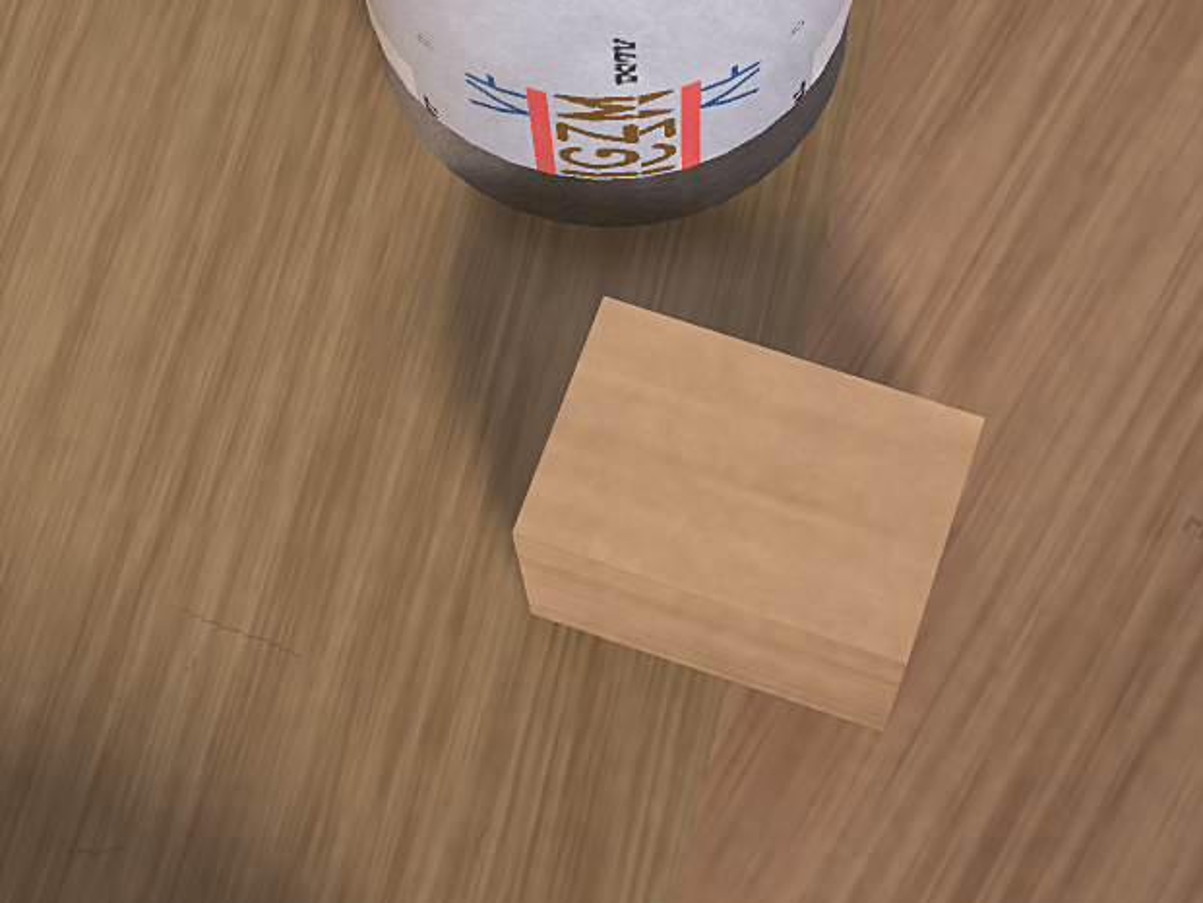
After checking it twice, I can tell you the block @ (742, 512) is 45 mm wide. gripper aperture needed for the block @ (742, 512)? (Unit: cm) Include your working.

True size = 4.5 cm (your figure)
So the width is 4.5 cm.
